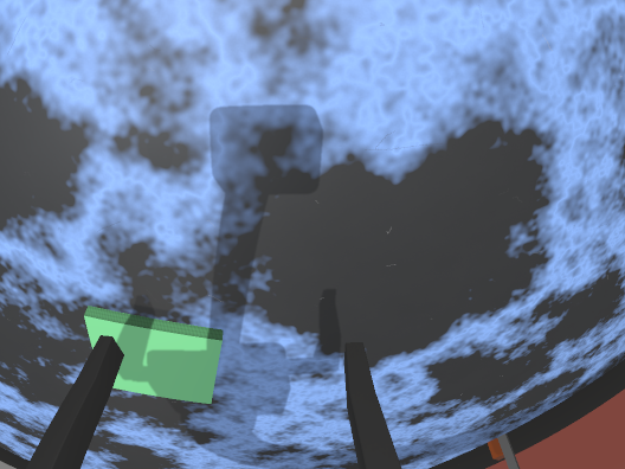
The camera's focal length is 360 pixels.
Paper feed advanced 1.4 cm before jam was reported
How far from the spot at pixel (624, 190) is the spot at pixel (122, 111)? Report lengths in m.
The segment joining the spot at pixel (122, 111) and the spot at pixel (624, 190) has a length of 0.24 m.

